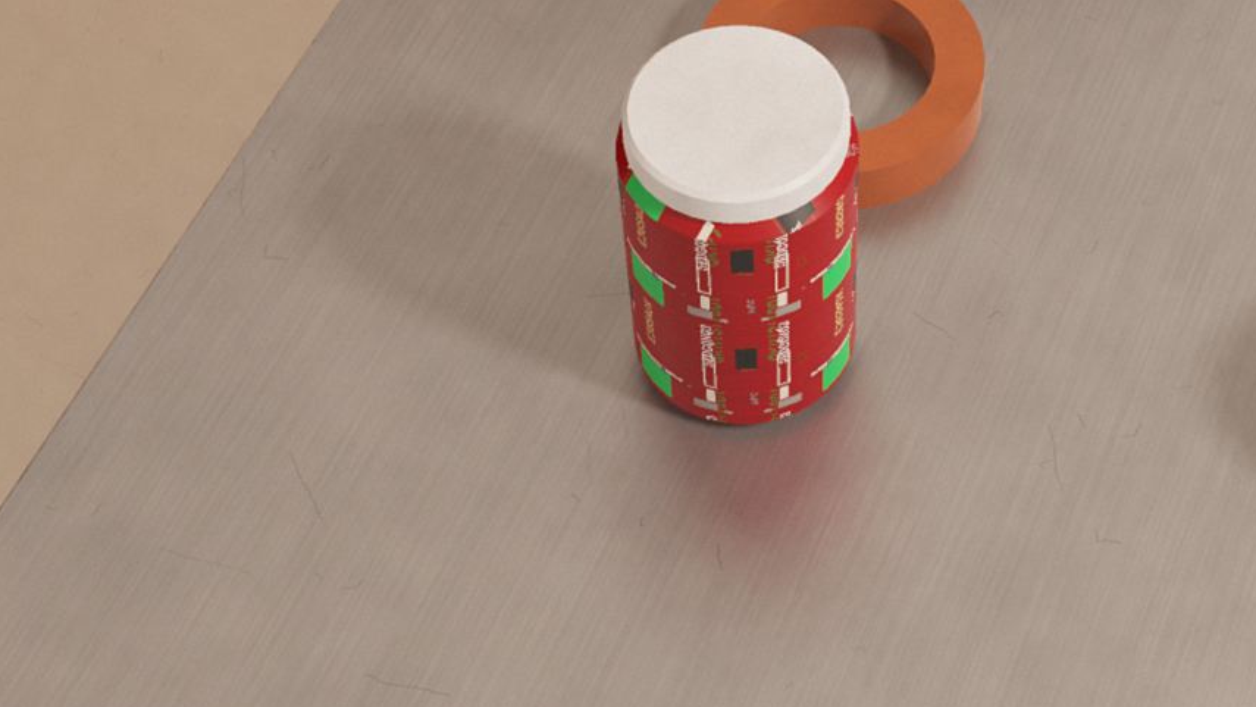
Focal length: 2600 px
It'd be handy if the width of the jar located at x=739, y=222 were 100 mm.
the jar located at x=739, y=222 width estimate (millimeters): 80
